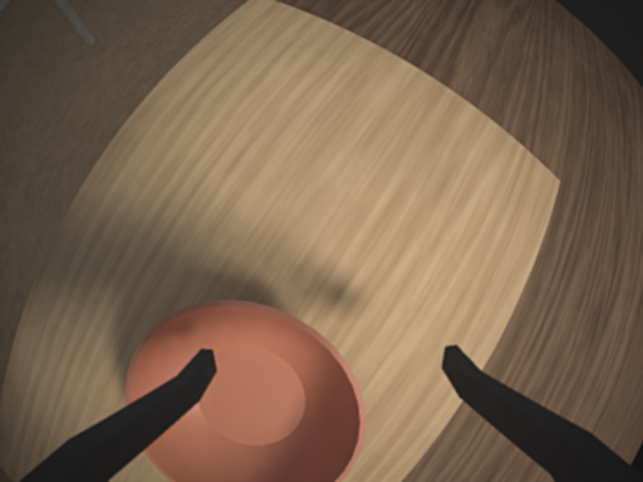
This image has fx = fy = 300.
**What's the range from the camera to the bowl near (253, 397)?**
6.5 in.

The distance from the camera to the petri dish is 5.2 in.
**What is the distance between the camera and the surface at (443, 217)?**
7.5 in.

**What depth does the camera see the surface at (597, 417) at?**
6.9 in.

